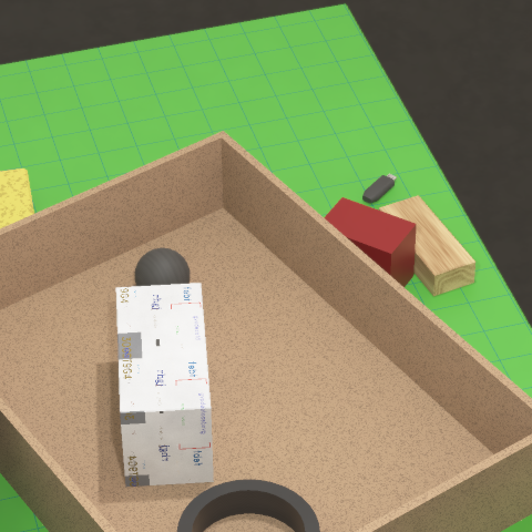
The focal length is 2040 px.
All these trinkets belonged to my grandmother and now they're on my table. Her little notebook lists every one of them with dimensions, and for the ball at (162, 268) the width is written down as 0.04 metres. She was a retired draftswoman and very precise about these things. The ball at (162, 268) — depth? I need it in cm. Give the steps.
Actual size: about 4.0 cm, as given
Endpoints: (136, 267), (187, 267)
Apparent size = 187 - 136 = 51 px
Depth = focal length * actual size / apparent size = 2040 * 4.0 / 51 = 160.0 cm
